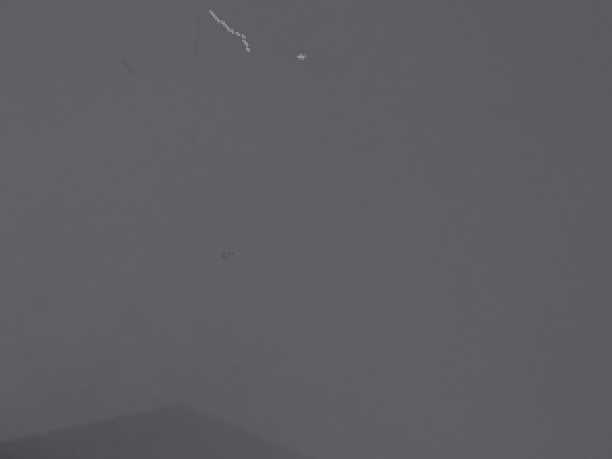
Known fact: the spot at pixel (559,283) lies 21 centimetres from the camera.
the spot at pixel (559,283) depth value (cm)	21
